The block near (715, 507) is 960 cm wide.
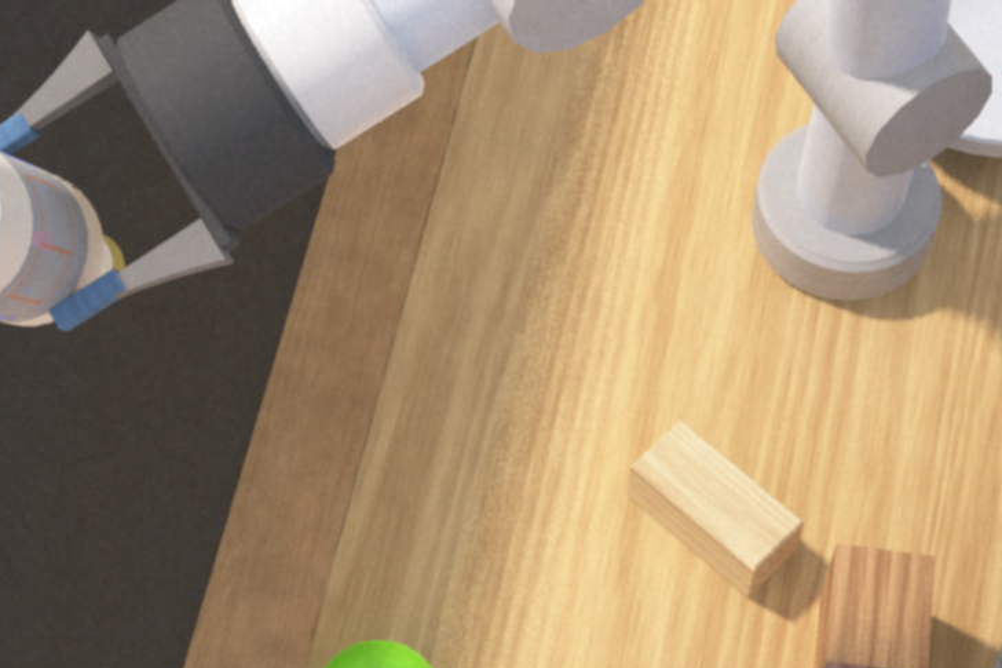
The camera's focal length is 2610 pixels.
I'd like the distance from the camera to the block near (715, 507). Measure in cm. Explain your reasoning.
960 cm can't be right, so I'll go by the picture.
True size ≈ 4.4 cm
Edge pixels: (684, 542), (743, 472)
Size in pixels = √((743 − 684)² + (542 − 472)²) = 92 px
Distance from the camera = focal length × true size / size in pixels = 2610 × 4.4 / 92 = 124.8 cm
